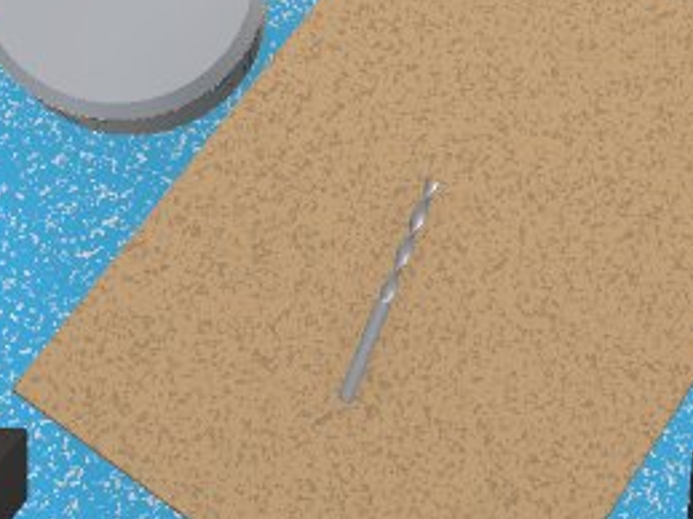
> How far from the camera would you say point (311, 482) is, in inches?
10.2
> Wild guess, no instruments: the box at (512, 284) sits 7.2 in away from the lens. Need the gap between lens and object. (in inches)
10.5
